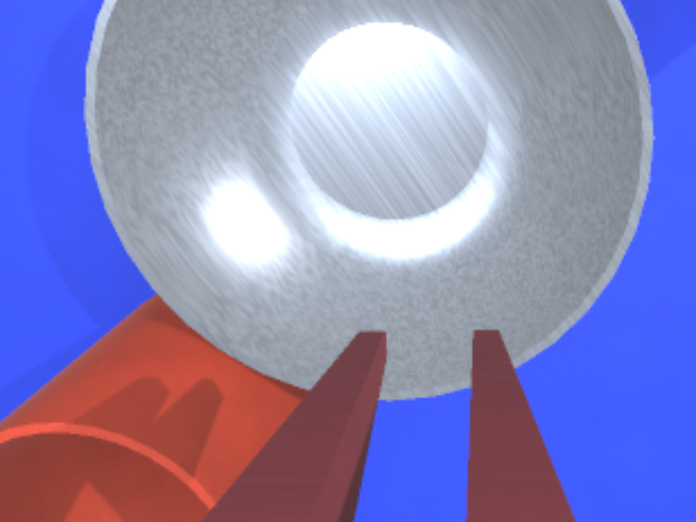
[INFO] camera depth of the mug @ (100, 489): 284 millimeters
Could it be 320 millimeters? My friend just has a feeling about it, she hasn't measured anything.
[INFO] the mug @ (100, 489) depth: 284 millimeters
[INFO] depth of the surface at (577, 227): 211 millimeters
